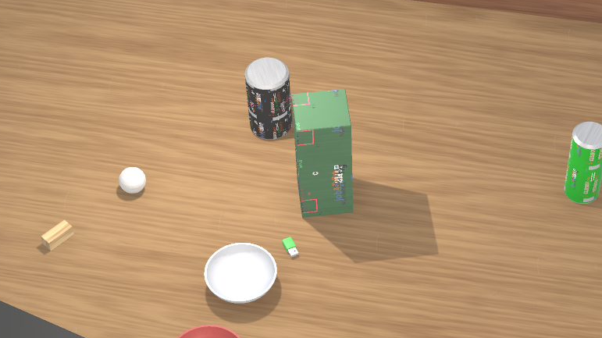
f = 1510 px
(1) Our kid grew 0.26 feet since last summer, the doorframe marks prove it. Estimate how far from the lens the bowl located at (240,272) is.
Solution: 7 feet.
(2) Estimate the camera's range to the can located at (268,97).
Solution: 7 feet.
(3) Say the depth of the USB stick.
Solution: 7 feet.
